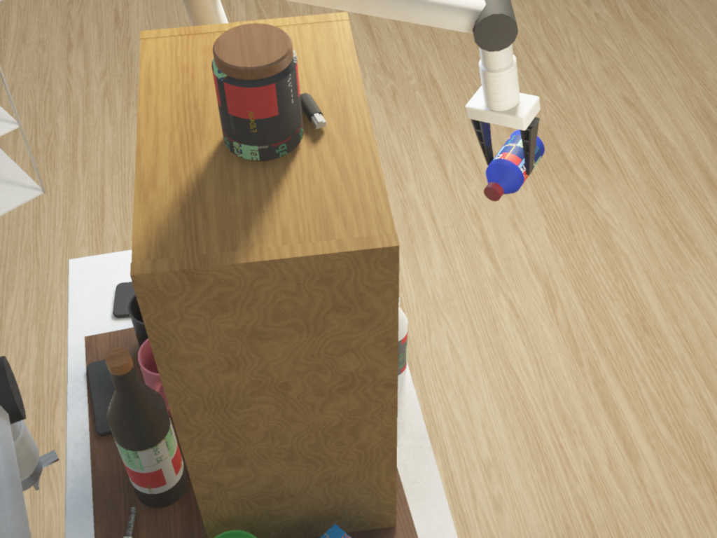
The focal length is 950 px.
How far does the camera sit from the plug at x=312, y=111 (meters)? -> It's roughly 1.032 metres from the lens.
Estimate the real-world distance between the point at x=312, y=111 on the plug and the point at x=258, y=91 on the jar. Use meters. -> It comes to 0.118 metres.
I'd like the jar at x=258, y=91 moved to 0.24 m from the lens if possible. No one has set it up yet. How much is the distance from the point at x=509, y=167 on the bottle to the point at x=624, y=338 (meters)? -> Just about 0.963 metres.
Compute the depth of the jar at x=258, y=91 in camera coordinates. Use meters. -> Close to 0.924 metres.
